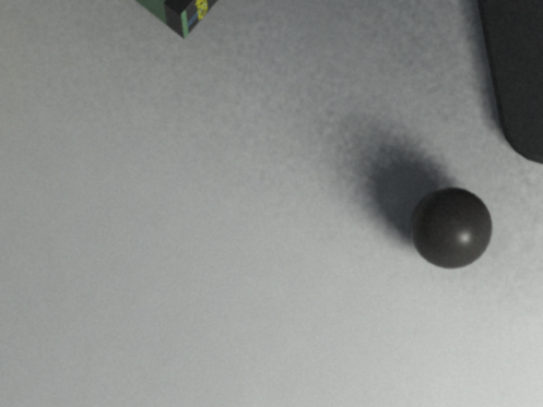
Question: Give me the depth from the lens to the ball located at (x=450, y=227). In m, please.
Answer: 2.21 m

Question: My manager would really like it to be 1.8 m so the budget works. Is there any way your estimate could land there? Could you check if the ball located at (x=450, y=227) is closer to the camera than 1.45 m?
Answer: no

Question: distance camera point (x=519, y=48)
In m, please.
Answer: 2.27 m

